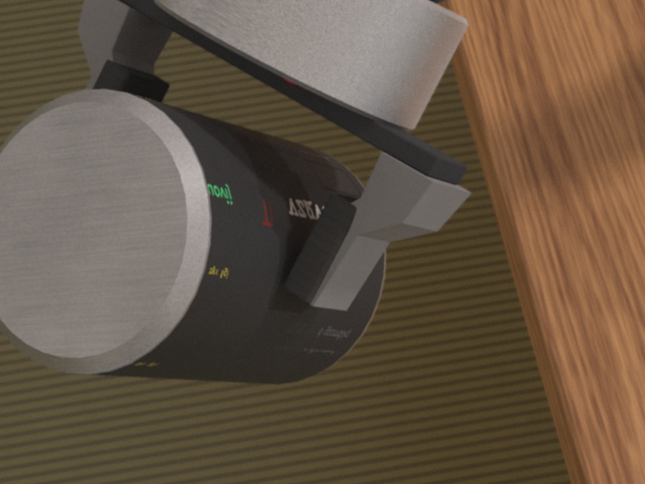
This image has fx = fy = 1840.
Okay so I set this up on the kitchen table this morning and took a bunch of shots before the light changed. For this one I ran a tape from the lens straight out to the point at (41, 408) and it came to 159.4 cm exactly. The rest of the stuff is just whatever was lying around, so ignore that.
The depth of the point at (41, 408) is 159.4 cm.
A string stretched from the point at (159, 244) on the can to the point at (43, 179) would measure 4 cm.
